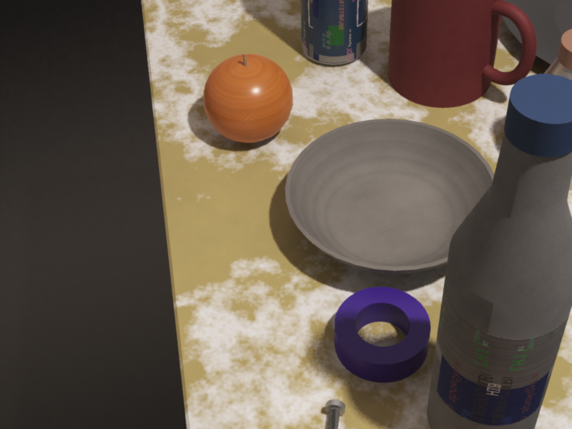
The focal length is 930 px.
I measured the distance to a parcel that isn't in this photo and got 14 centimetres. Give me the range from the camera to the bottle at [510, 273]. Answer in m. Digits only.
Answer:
0.4
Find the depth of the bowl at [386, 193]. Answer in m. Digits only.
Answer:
0.645
